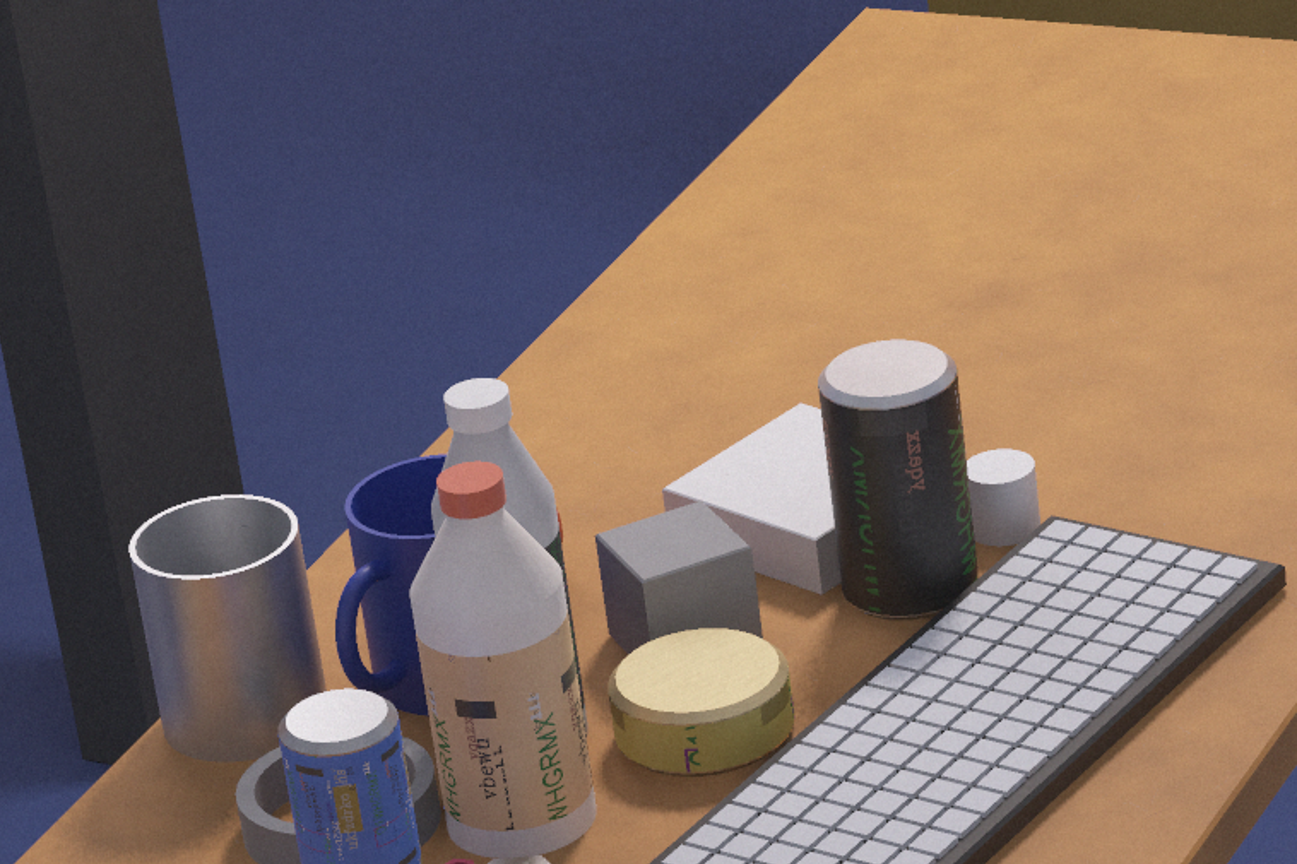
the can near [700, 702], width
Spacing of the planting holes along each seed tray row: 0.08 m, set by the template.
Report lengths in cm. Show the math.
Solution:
Depth ≈ 266.0 cm
Endpoints: (611, 713), (791, 691)
Span in the image = √((791 − 611)² + (713 − 691)²) = 181 px
Focal length ≈ 5720 px
Actual span = depth × span in the image / focal length = 266.0 × 181 / 5720 = 8.4 cm
